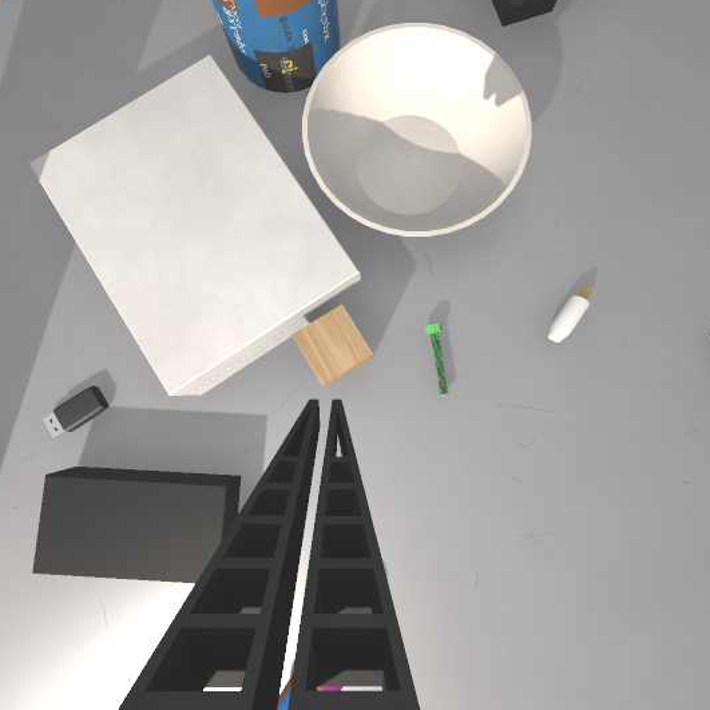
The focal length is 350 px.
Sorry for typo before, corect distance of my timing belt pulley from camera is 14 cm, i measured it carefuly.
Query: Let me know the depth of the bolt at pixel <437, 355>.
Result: About 21.4 cm
